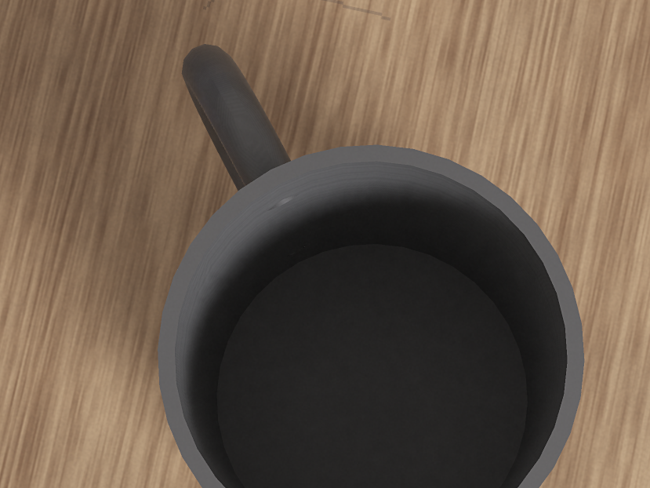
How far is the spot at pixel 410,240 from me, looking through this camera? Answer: 49.8cm
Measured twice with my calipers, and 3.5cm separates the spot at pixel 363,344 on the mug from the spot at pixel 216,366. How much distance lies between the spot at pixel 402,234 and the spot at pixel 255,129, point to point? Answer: 8cm
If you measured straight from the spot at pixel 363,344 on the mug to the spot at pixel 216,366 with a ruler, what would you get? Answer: 3.5cm
